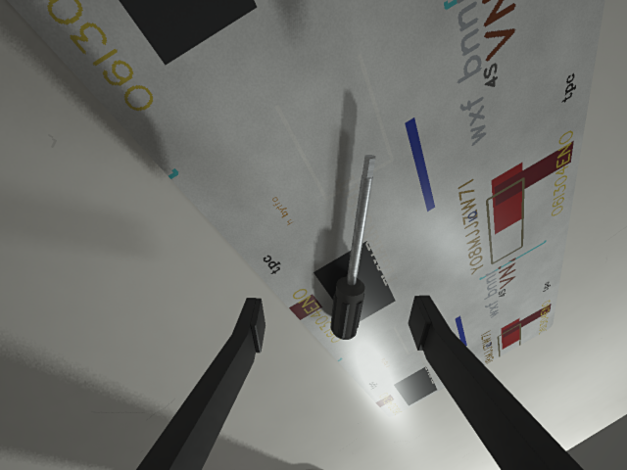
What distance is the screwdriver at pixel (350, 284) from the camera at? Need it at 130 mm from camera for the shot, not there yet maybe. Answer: 170 mm
